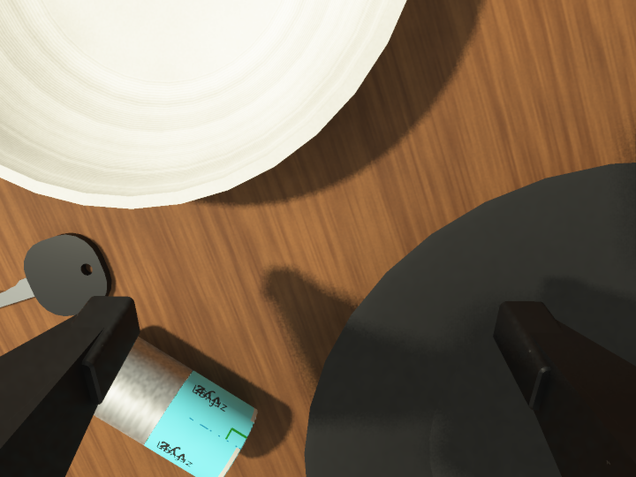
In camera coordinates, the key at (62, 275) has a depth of 15.5cm.
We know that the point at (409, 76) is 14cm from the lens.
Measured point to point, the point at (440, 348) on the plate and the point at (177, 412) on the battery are 8.4cm apart.
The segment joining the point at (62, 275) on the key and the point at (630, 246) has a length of 17.8cm.
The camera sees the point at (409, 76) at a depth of 14cm.
